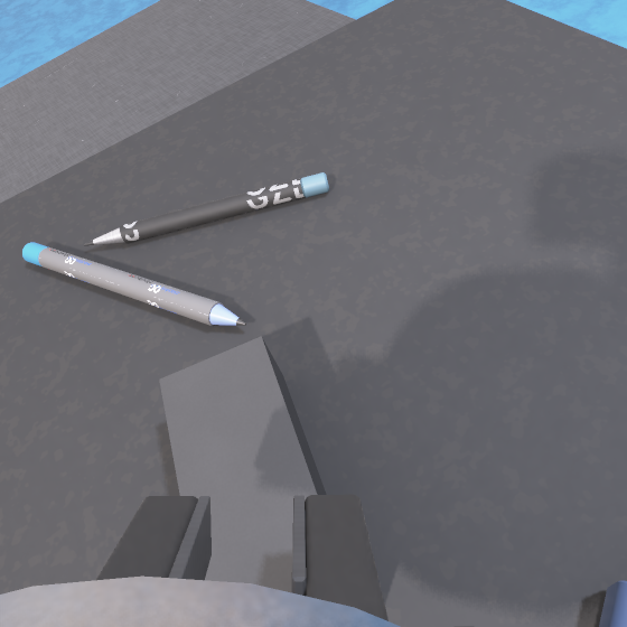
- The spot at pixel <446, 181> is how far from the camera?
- 244 millimetres
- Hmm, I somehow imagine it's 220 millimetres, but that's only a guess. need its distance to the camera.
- 244 millimetres
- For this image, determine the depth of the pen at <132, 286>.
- 234 millimetres
